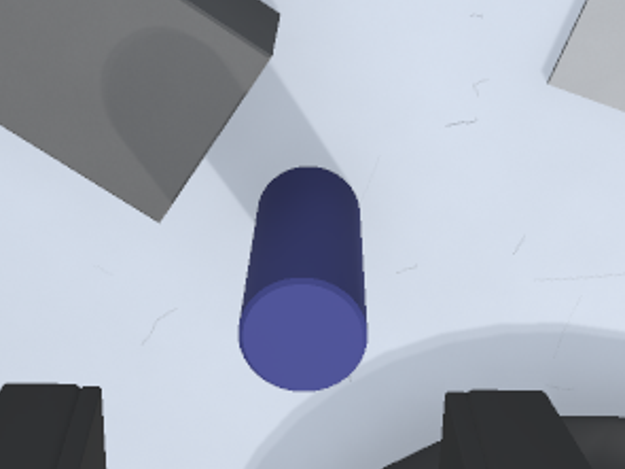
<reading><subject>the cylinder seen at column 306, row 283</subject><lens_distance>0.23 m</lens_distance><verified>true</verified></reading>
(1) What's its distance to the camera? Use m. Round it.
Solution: 0.23 m.
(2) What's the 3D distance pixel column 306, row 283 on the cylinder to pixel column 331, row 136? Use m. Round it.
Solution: 0.07 m.
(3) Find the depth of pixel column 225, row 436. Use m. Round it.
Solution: 0.33 m.
